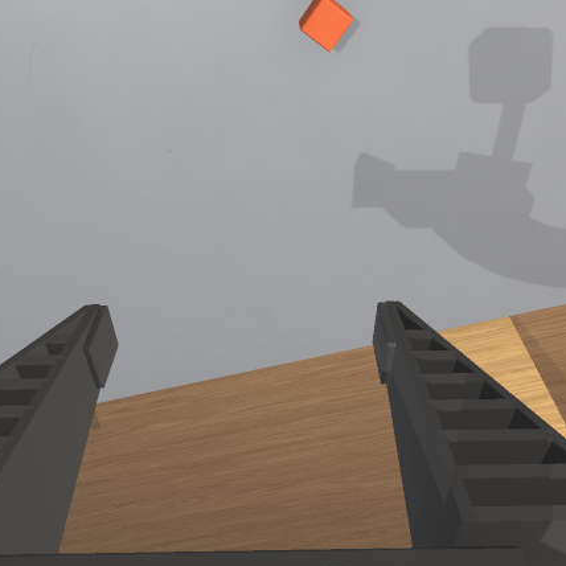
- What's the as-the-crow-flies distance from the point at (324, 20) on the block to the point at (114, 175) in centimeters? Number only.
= 22.3
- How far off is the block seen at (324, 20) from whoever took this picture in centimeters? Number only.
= 34.7
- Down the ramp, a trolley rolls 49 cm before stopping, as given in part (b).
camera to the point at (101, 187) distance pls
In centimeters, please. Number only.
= 45.9
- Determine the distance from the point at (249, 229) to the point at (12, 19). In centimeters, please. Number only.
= 25
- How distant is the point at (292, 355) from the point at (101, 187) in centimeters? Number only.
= 28.5
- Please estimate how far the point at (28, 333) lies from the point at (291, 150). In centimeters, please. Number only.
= 36.2
